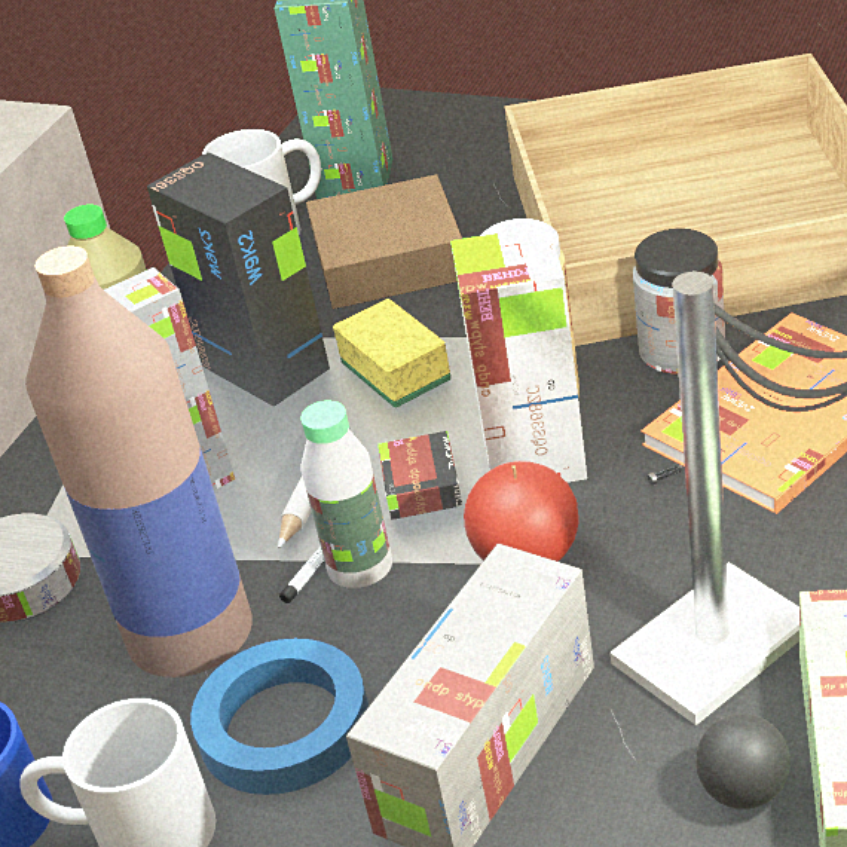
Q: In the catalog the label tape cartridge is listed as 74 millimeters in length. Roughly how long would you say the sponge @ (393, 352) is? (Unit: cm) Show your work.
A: Distance ≈ 136.0 cm
Edges: (351, 316), (433, 387)
Span in the image = sqrt((433 - 351)^2 + (387 - 316)^2) = 108 px
Focal length ≈ 1670 px
Real span = distance * span in the image / focal length = 136.0 * 108 / 1670 = 8.8 cm
